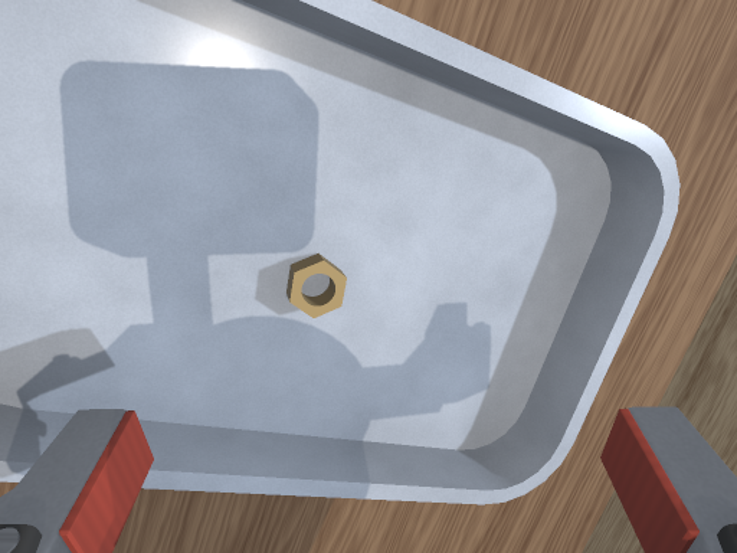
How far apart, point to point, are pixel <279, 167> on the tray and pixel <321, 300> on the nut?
50 millimeters
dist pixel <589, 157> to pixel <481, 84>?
72 millimeters
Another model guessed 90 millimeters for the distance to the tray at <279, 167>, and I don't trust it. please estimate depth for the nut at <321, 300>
177 millimeters
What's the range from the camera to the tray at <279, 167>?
163 millimeters
